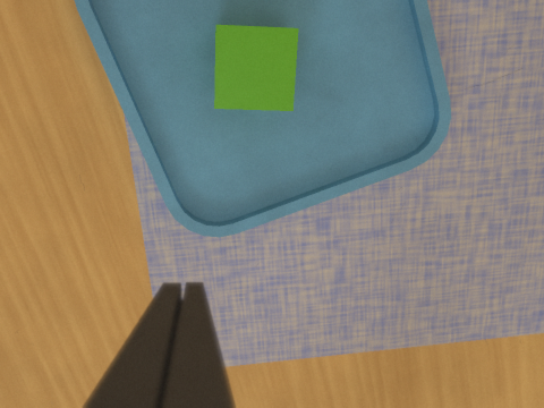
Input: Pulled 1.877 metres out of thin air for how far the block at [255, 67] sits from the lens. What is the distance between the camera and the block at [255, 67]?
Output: 0.252 metres
